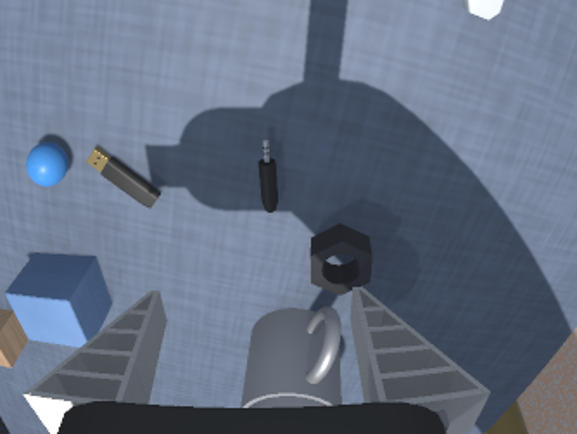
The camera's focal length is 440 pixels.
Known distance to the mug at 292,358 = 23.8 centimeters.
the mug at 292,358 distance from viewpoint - 23.8 centimeters
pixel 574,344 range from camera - 47.5 centimeters
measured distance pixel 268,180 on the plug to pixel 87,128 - 10.1 centimeters
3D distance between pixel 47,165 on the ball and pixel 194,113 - 8.2 centimeters
